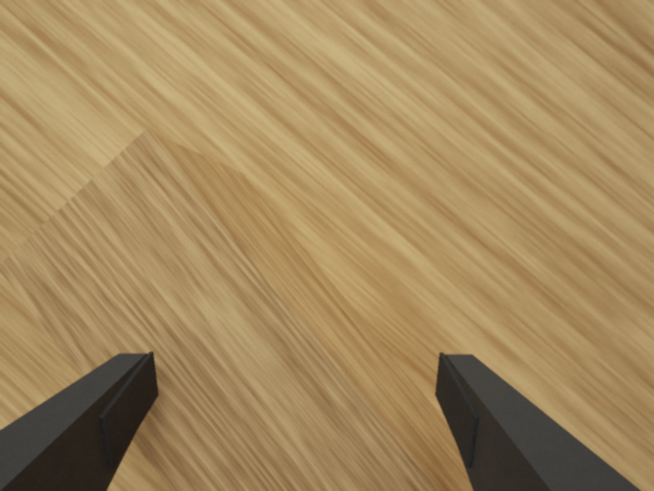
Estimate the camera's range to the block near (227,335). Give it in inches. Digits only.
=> 4
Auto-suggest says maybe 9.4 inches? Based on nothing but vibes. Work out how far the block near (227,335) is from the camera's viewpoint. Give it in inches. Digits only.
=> 4
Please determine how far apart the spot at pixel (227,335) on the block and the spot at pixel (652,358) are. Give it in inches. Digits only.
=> 7
